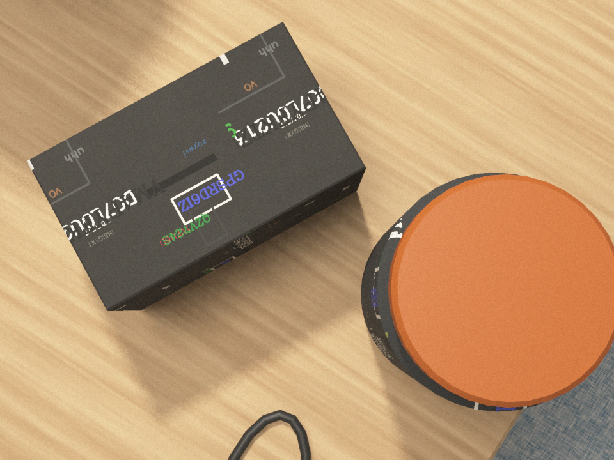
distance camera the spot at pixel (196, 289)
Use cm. 42.4cm.
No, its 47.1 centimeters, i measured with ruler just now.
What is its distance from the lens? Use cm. 47.1cm.
